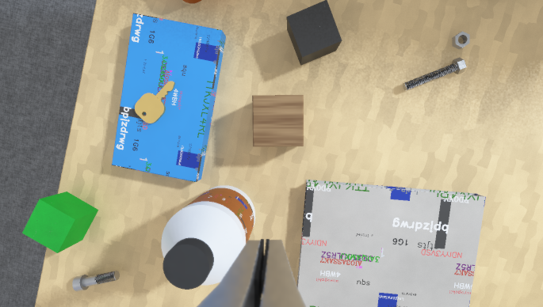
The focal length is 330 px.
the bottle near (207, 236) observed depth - 22.5 centimetres
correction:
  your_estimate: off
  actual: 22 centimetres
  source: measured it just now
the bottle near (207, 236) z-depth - 22 centimetres
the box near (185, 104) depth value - 30.2 centimetres
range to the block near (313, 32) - 27.8 centimetres
